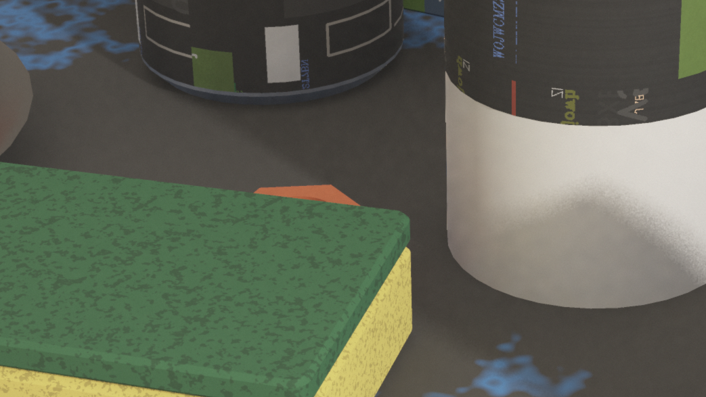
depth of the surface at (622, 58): 15.5 inches
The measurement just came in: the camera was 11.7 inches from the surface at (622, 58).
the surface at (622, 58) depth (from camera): 11.7 inches
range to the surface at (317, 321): 10.9 inches
